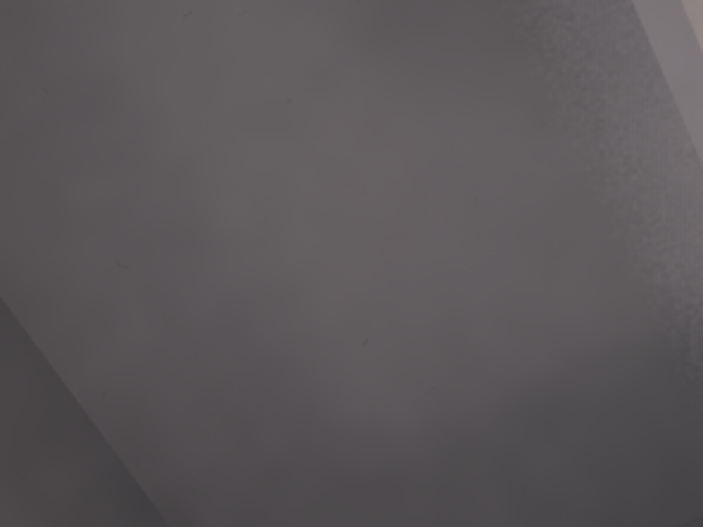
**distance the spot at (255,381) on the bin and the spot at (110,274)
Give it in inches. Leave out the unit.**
1.1

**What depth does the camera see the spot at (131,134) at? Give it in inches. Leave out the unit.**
7.8

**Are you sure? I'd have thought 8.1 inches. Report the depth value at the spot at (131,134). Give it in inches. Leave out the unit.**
7.8

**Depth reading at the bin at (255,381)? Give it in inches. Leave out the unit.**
8.3

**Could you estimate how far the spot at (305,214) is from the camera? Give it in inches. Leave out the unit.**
7.8

